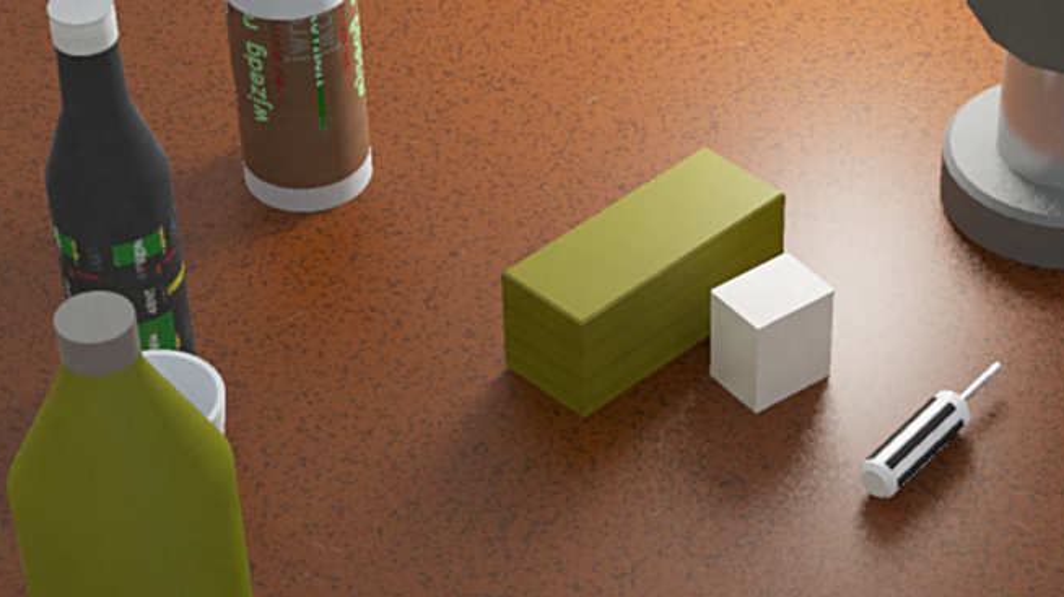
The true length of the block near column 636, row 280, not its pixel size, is 16 cm.
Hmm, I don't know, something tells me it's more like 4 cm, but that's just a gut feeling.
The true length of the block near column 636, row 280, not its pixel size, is 16 cm.
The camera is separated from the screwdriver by 154 cm.
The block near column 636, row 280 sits 157 cm from the camera.
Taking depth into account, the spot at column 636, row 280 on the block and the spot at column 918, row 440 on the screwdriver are 16 cm apart.
